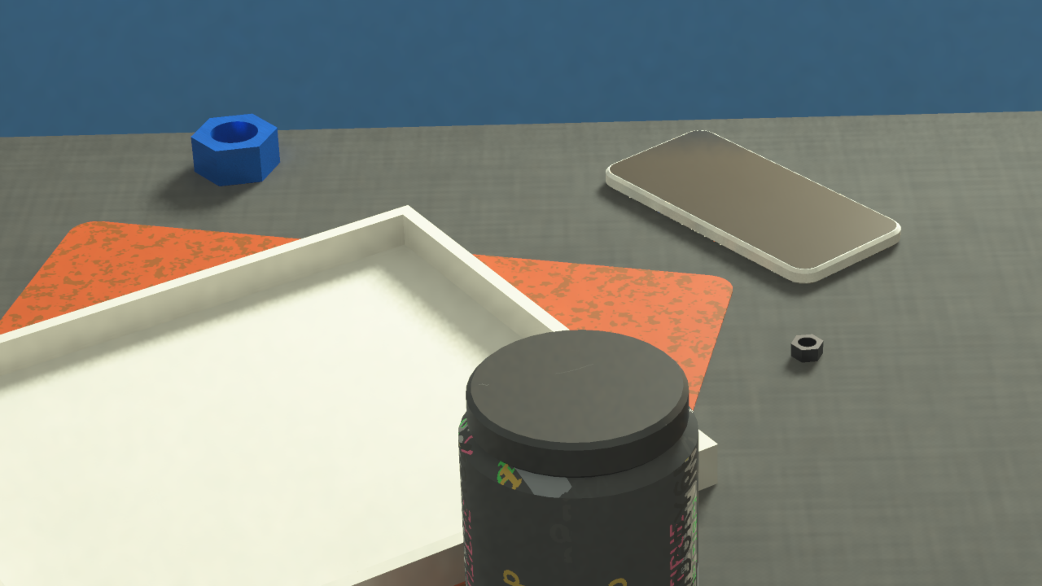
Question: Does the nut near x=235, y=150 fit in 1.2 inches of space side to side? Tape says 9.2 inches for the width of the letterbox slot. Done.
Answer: no

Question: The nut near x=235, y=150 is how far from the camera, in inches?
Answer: 54.2

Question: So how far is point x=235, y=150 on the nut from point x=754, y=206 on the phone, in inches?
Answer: 10.4

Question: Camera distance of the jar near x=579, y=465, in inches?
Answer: 37.8

